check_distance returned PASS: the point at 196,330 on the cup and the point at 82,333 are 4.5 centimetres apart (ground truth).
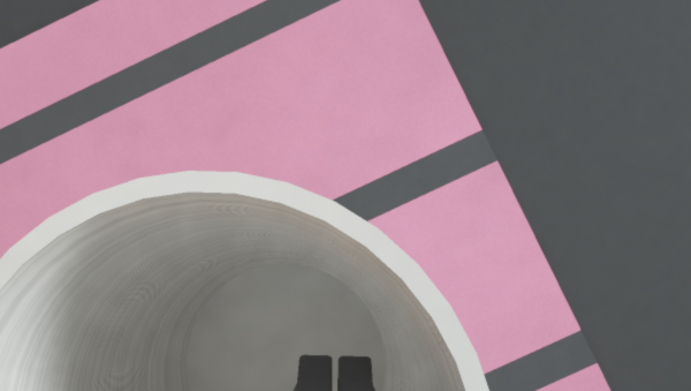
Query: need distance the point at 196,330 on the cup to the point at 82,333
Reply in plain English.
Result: According to the information above, 4.5 centimetres.
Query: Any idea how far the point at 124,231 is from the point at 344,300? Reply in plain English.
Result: Straight line: 6.6 centimetres.
